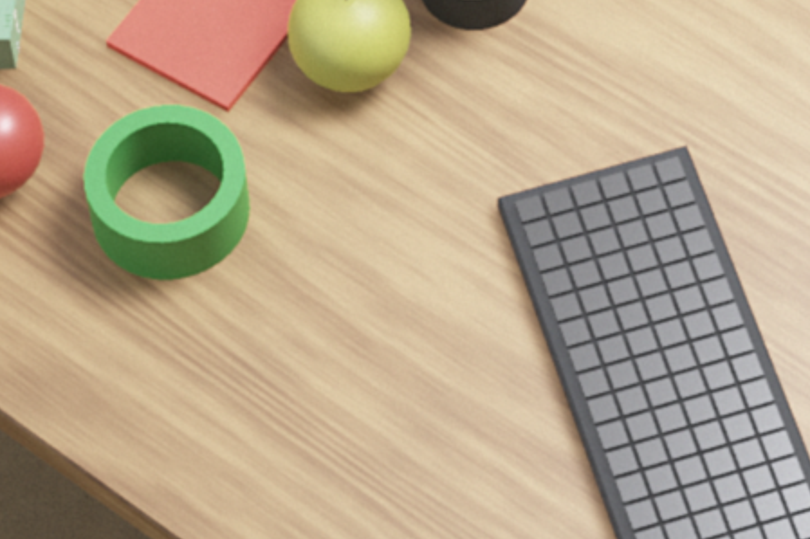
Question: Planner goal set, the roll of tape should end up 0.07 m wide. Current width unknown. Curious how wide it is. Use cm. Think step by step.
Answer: Distance from the camera: about 252.5 cm
Endpoints: (89, 202), (246, 181)
Size in pixels = sqrt((246 - 89)^2 + (202 - 181)^2) = 158 px
Focal length: about 3970 px
Physical size = distance from the camera * size in pixels / focal length = 252.5 * 158 / 3970 = 10.0 cm
